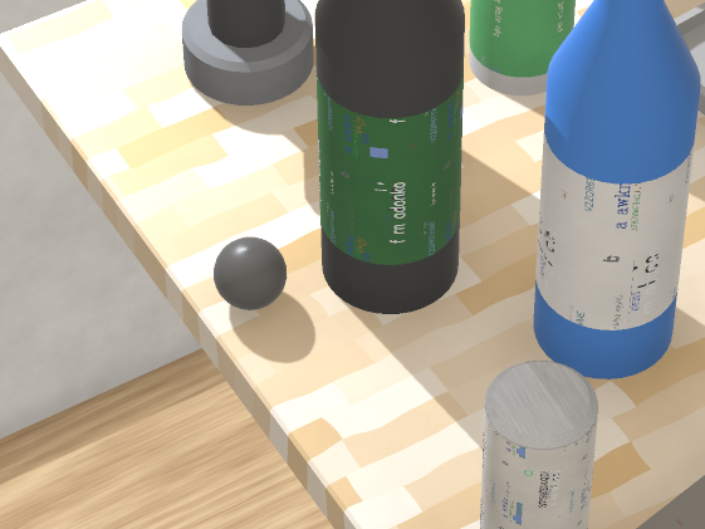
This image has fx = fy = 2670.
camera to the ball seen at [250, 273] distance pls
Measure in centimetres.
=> 143 cm
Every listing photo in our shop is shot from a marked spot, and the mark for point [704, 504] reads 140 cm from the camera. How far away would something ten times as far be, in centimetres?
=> 1400 cm
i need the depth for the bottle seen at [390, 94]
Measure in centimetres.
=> 141 cm
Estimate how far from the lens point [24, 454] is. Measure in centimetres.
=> 255 cm
